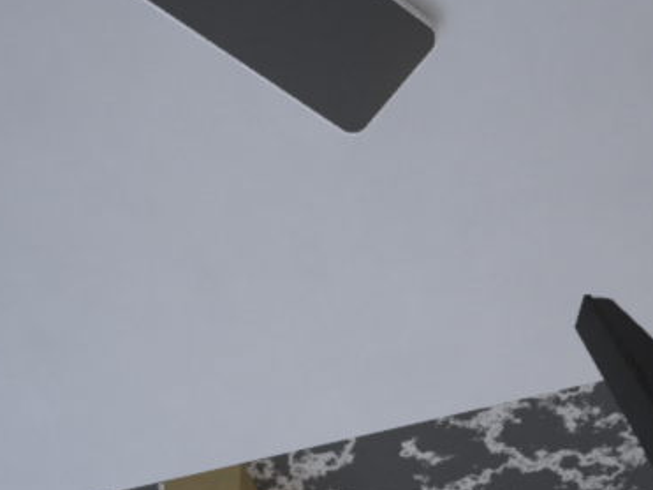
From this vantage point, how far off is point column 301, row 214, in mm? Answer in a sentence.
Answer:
The depth at point column 301, row 214 is 399 millimetres.
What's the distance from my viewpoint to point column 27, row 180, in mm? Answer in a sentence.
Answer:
The z-distance from the camera to point column 27, row 180 is 376 millimetres.
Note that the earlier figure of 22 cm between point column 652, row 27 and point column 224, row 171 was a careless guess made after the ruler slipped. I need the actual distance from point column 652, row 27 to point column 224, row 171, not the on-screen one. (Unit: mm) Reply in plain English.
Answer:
Straight-line distance, point column 652, row 27 to point column 224, row 171: 223 millimetres.
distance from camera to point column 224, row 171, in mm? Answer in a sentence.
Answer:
Point column 224, row 171 has a depth from the camera of 381 millimetres.
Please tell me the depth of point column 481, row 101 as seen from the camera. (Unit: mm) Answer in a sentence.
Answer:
The camera is separated from point column 481, row 101 by 369 millimetres.
